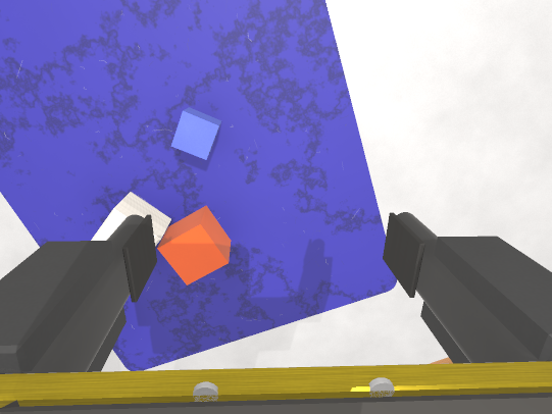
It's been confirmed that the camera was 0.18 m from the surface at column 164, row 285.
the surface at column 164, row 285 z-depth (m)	0.18
